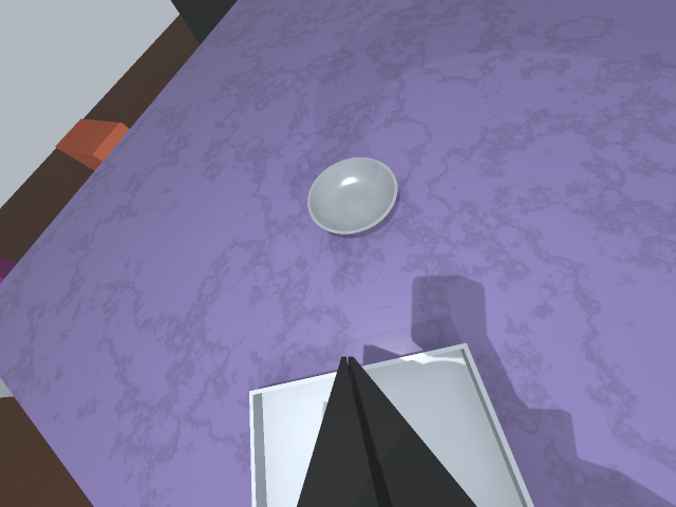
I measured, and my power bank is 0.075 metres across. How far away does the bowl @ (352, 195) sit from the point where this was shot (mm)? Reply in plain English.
The bowl @ (352, 195) sits 263 millimetres from the camera.
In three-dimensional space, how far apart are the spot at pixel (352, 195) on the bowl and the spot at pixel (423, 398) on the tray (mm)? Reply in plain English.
The 3D distance between the spot at pixel (352, 195) on the bowl and the spot at pixel (423, 398) on the tray comes to 196 millimetres.
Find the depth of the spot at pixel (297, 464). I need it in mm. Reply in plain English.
The range from the camera to the spot at pixel (297, 464) is 180 millimetres.
